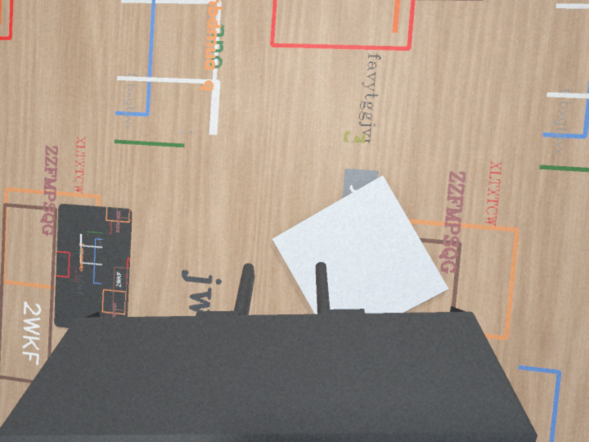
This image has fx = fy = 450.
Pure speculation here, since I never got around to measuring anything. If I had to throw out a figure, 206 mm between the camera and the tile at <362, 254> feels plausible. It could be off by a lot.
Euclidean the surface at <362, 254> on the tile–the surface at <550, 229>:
110 mm
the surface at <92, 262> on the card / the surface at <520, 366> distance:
283 mm
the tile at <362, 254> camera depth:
276 mm
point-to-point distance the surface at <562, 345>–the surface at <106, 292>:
291 mm
